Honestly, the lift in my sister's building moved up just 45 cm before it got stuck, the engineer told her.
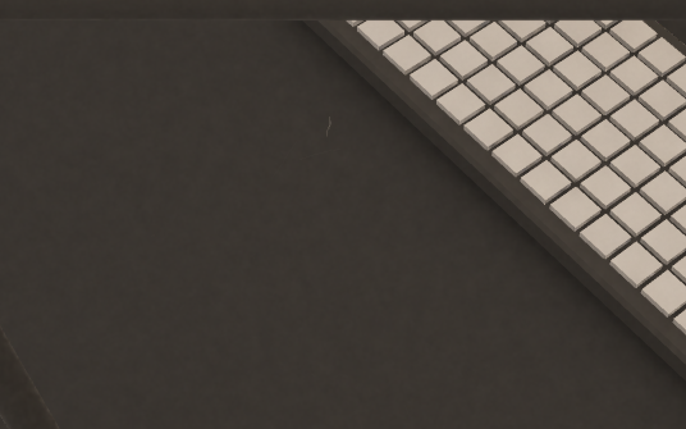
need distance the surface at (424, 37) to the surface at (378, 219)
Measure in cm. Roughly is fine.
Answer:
10 cm
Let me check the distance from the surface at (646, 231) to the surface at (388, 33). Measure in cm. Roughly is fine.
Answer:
16 cm
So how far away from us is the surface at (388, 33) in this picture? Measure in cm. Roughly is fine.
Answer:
72 cm
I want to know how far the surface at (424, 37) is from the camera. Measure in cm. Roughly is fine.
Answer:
72 cm
